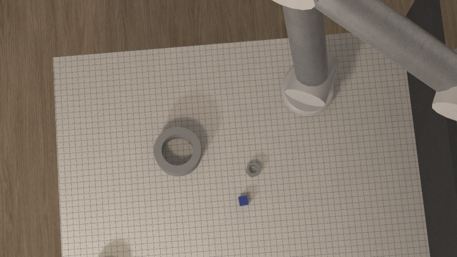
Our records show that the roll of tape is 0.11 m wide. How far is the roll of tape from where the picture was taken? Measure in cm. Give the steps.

Actual size ≈ 11.0 cm (as stated)
Endpoints: (153, 151), (201, 151)
Apparent size = 201 − 153 = 48 px
Focal length ≈ 900 px
Distance = focal length × actual size ÷ apparent size = 900 × 11.0 ÷ 48 = 206.2 cm
